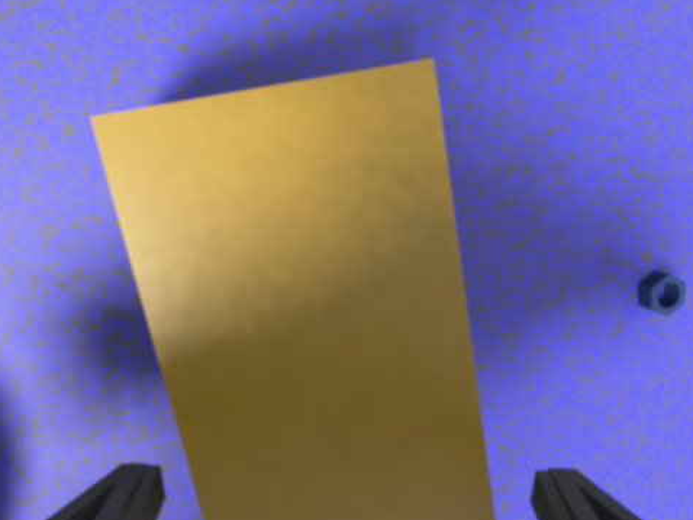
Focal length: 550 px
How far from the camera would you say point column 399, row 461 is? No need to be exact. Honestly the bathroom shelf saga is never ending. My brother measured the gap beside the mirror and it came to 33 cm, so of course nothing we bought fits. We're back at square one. 9 cm
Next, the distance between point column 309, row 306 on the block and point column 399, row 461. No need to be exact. 3 cm
